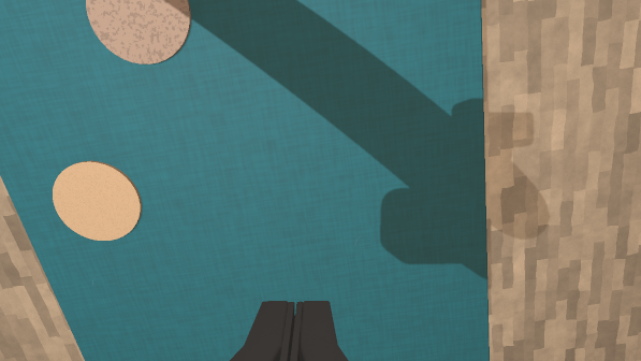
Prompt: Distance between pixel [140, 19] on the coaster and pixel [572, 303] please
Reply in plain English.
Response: About 1.443 m.

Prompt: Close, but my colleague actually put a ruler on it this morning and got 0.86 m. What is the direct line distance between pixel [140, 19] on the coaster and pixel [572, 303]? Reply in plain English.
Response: 0.86 m

